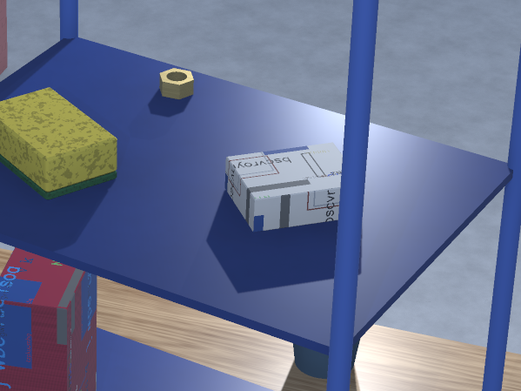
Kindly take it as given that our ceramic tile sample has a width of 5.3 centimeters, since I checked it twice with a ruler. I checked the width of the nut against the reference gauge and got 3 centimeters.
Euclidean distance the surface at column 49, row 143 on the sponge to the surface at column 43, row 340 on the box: 21 centimeters
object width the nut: 3 centimeters
